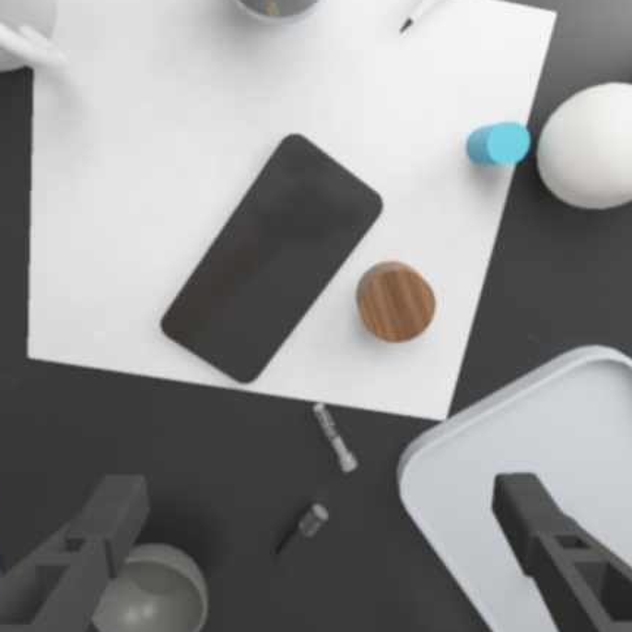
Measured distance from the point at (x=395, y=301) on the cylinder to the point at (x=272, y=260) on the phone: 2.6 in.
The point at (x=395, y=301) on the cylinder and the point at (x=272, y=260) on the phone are 2.6 in apart.
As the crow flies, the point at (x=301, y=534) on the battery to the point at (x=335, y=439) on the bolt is 2.6 in.
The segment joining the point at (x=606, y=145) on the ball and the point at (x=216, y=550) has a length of 12 in.
